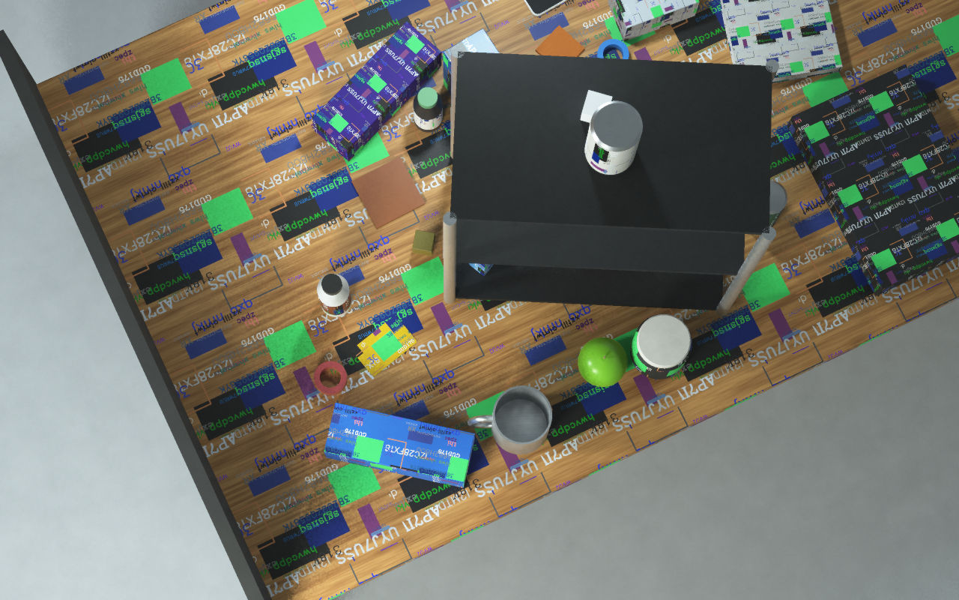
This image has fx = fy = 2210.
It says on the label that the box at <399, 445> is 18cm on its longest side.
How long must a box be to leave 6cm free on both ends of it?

30cm

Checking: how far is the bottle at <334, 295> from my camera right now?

277cm

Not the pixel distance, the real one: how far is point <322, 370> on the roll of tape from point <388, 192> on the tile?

25cm

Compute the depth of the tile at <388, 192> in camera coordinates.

290cm

